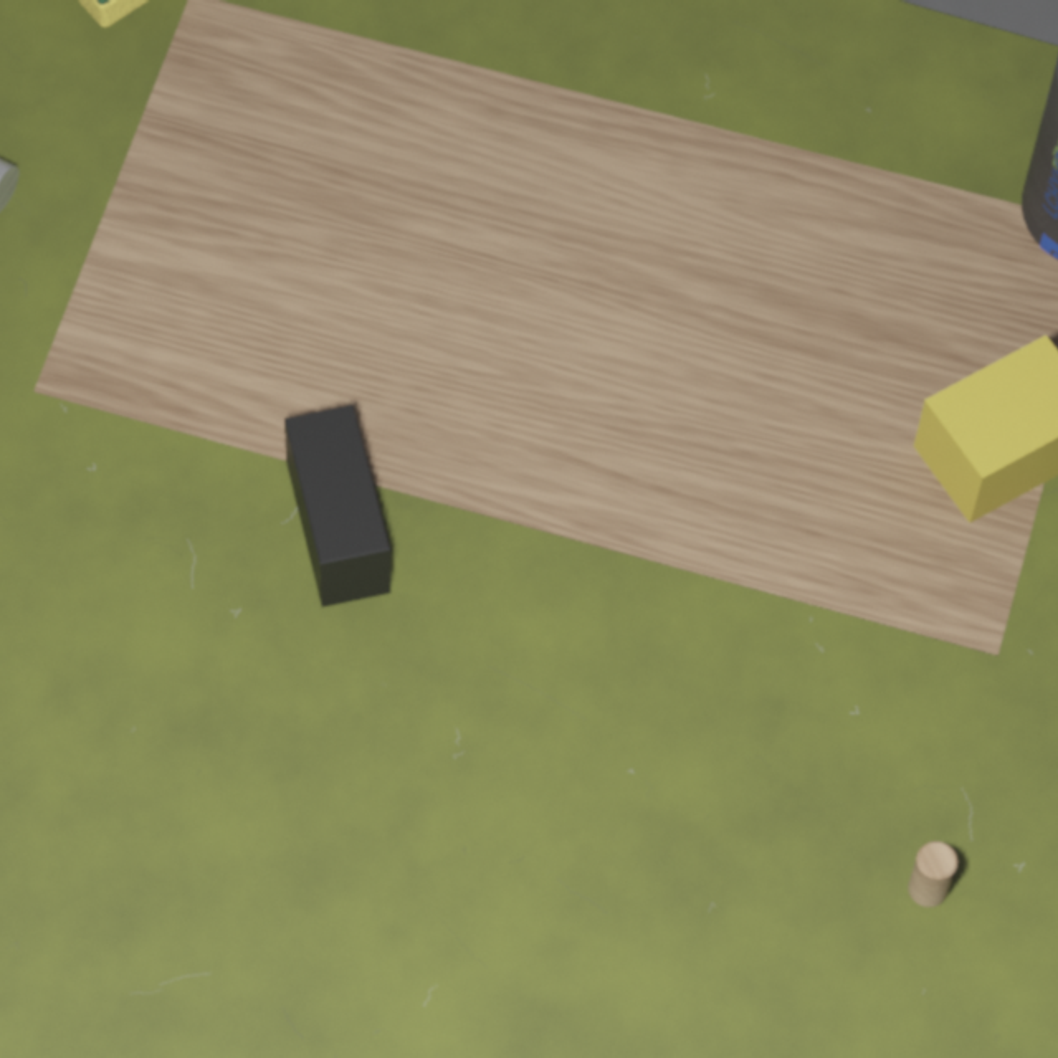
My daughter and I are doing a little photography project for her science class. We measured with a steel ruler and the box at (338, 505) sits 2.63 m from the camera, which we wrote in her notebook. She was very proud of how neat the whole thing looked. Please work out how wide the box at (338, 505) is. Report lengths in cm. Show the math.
Depth ~ 263.0 cm (as stated)
Edge pixels: (300, 514), (376, 496)
Span in pixels = sqrt((376 - 300)**2 + (514 - 496)**2) = 78 px
Focal length ~ 4040 px
Actual span = depth * span in pixels / focal length = 263.0 * 78 / 4040 = 5.1 cm
